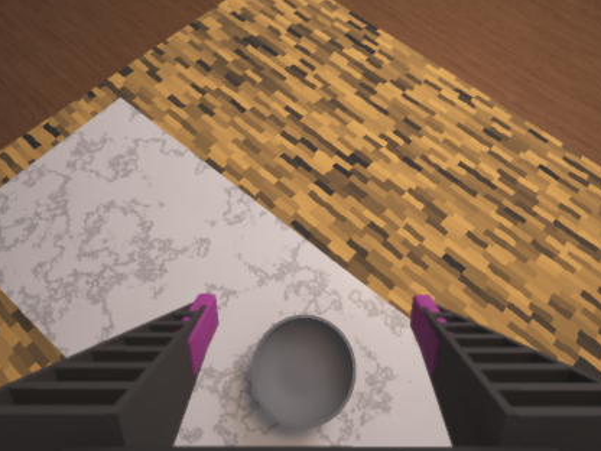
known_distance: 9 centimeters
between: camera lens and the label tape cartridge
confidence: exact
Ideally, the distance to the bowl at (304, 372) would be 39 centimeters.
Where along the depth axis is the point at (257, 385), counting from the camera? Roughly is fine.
29 centimeters, roughly.

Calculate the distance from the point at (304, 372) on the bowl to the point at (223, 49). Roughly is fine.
Around 43 centimeters, point to point.

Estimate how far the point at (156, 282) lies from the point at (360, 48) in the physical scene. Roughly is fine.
~41 centimeters

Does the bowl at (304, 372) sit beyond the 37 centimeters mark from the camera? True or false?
False

